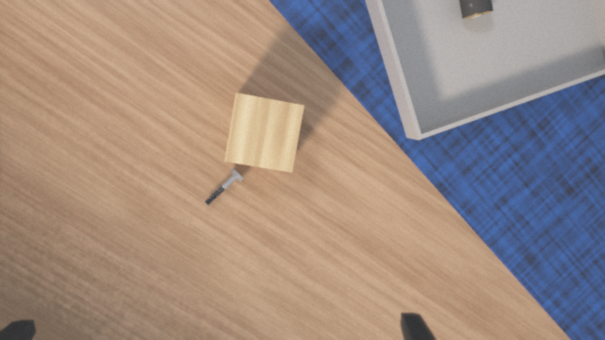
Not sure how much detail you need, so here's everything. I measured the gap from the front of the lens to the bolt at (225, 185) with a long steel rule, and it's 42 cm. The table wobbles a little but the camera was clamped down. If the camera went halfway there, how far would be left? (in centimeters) 21
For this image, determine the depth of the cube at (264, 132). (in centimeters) 37.5
